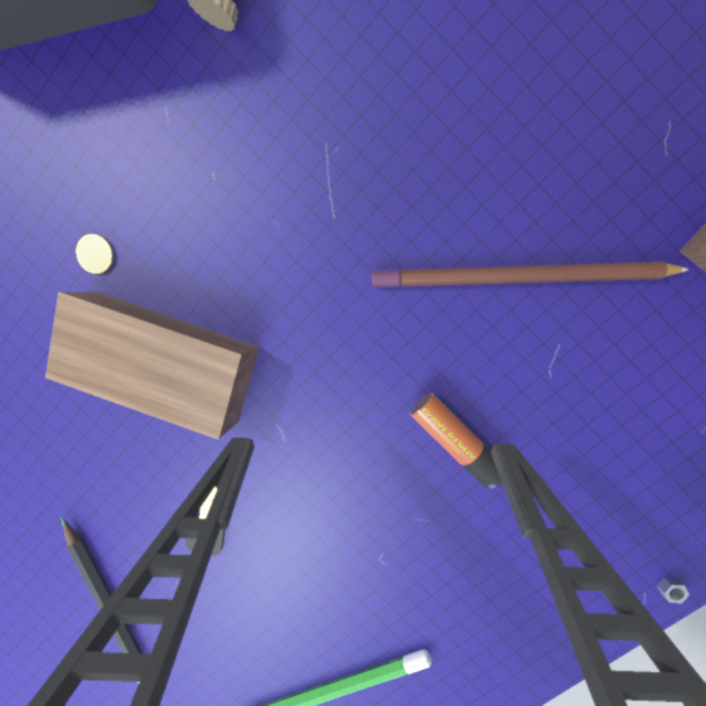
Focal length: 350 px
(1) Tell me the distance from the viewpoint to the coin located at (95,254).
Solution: 172 mm
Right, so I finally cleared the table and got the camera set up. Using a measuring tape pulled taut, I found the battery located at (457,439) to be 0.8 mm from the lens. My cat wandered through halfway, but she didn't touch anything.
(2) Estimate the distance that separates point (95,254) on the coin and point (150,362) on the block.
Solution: 66 mm
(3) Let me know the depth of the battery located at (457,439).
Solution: That 0.8 mm doesn't fit this picture. I'd estimate 158 mm.
